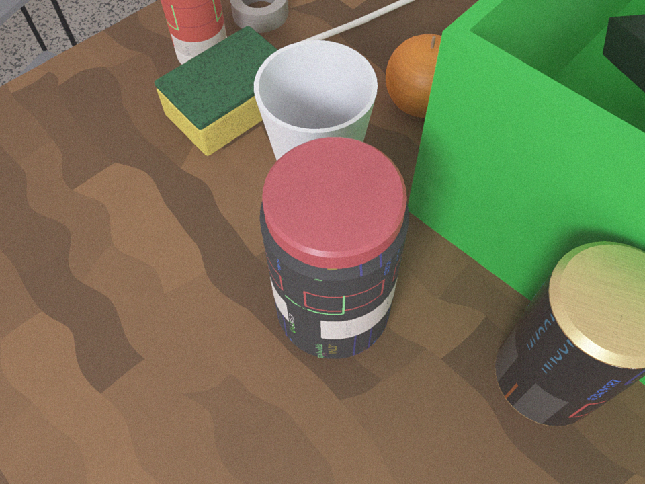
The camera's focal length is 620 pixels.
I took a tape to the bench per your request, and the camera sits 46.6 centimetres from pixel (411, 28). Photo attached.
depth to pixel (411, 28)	46.6 centimetres
